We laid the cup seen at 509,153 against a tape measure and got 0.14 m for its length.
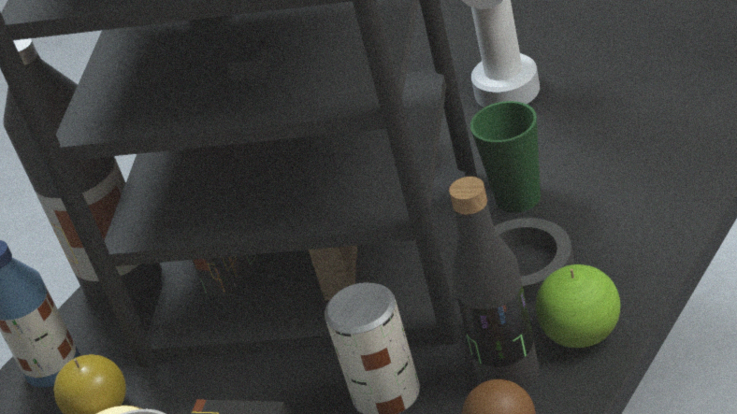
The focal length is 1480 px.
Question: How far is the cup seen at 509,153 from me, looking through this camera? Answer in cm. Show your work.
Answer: Physical size = 14.0 cm (as stated)
Edge pixels: (502, 102), (509, 211)
Apparent size = √((509 − 502)² + (211 − 102)²) = 109 px
Distance from the camera = focal length × physical size ÷ apparent size = 1480 × 14.0 ÷ 109 = 190.1 cm
